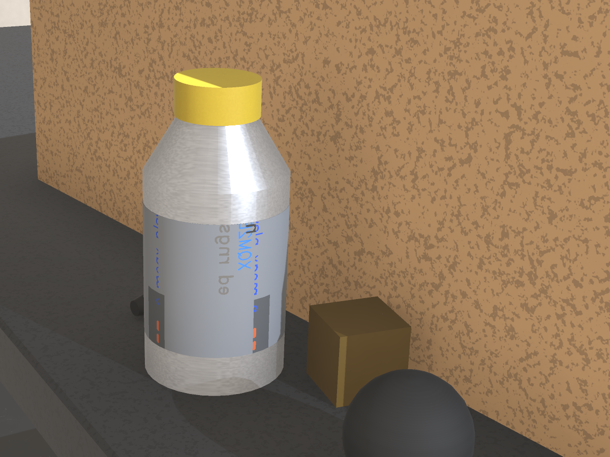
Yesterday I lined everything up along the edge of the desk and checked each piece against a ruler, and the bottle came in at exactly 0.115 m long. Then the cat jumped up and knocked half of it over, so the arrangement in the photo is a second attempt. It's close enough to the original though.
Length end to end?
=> 0.115 m
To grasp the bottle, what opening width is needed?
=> approx. 0.051 m
